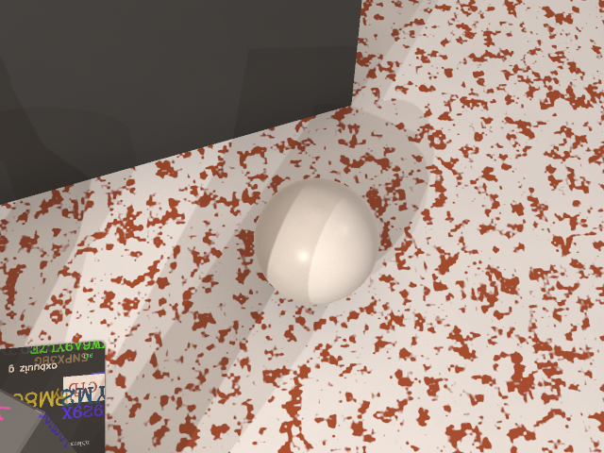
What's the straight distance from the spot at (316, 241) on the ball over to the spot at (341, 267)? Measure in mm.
16 mm
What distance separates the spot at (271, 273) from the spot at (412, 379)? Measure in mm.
81 mm
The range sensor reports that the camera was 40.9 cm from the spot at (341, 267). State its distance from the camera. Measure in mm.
409 mm
